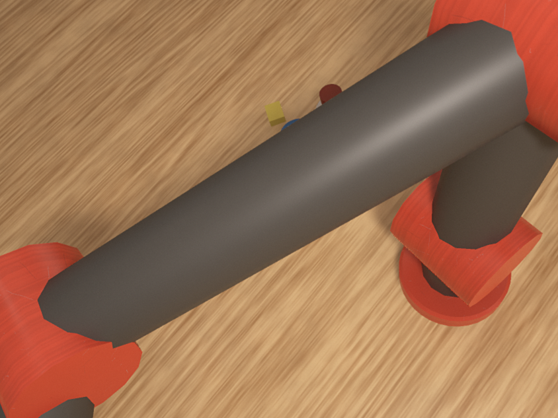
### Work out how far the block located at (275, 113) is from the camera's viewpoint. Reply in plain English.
The distance between the lens and the block located at (275, 113) is 760 mm.

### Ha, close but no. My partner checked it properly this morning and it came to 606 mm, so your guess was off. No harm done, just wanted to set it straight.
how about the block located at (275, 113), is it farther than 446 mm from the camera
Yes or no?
Yes

